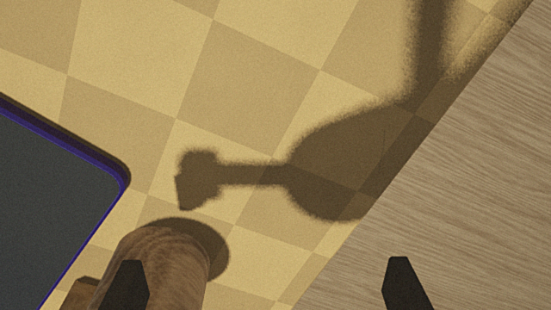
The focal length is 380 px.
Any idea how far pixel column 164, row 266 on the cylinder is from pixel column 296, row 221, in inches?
I'd say 2.6 inches.

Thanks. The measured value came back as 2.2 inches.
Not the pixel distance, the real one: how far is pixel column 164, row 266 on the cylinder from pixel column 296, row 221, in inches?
It comes to 2.2 inches.

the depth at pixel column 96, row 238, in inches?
It's 6.6 inches away.

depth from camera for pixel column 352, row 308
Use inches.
43.3 inches from the camera.

